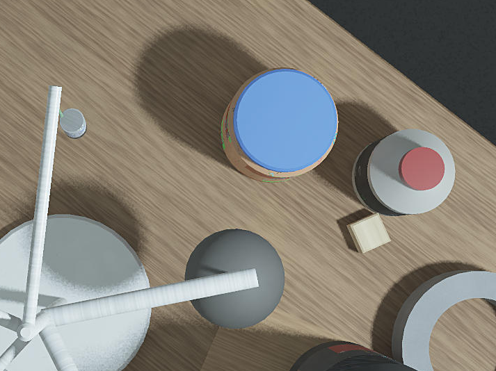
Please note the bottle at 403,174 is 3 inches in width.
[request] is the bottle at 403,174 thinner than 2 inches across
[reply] No.
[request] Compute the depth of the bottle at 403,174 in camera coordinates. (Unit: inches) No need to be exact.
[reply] The camera is 56 inches from the bottle at 403,174.
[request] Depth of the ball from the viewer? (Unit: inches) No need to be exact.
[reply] The camera is 52 inches from the ball.
